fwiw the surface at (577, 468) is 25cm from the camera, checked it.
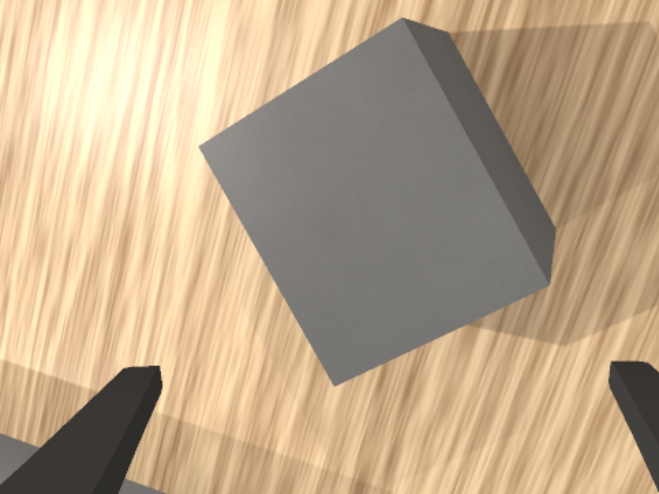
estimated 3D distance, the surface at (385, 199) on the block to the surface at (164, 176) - 12cm.
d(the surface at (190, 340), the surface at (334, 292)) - 11cm.
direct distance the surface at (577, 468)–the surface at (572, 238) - 8cm.
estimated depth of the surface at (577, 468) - 25cm.
